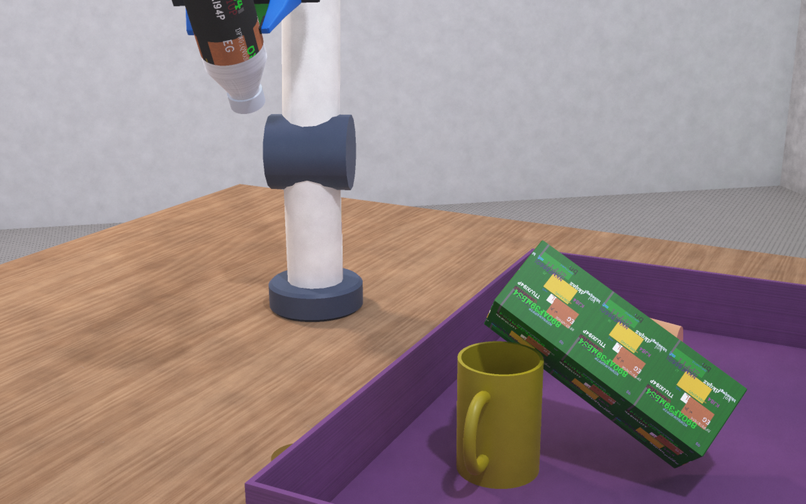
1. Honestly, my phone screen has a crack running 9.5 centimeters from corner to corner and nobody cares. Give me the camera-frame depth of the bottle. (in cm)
74.3
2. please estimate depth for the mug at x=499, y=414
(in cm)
76.2
